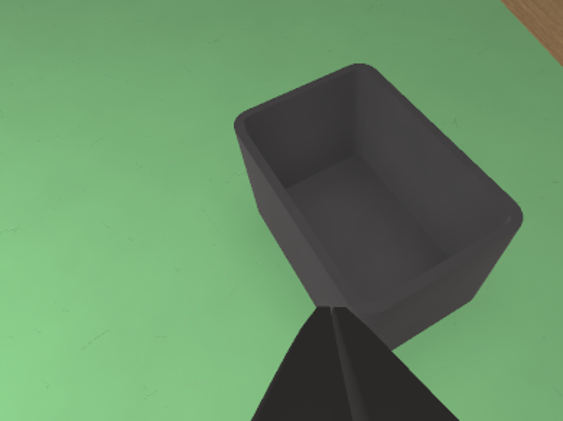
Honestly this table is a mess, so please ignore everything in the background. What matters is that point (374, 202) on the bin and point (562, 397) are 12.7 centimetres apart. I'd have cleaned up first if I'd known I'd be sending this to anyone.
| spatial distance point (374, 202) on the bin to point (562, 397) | 12.7 centimetres |
